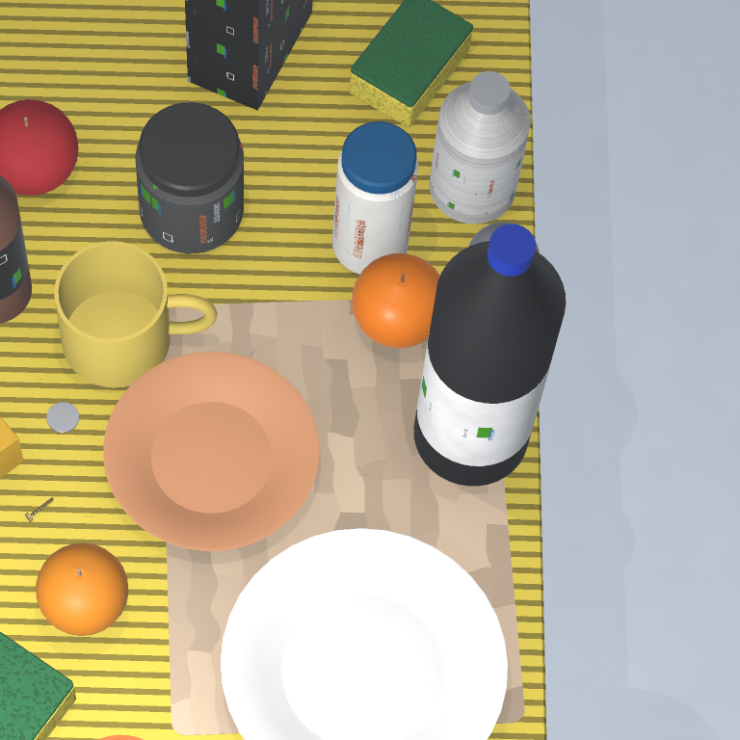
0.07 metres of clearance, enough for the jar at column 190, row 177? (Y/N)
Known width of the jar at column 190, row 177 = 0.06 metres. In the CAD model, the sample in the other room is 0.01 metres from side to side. Y.
